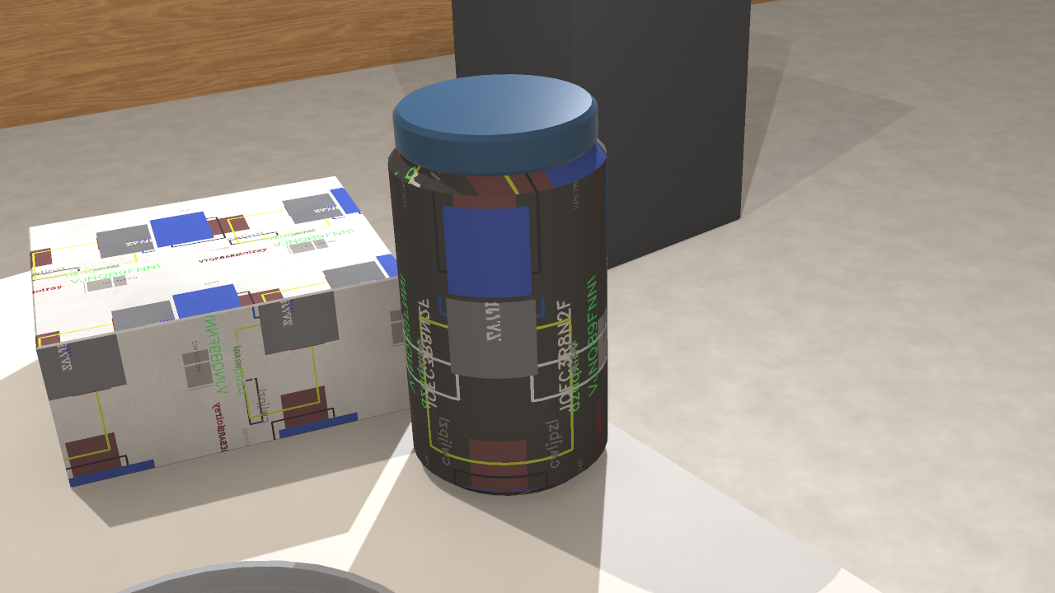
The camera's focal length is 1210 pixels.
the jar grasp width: 0.078 metres
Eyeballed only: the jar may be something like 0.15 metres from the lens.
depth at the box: 0.484 metres
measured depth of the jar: 0.426 metres
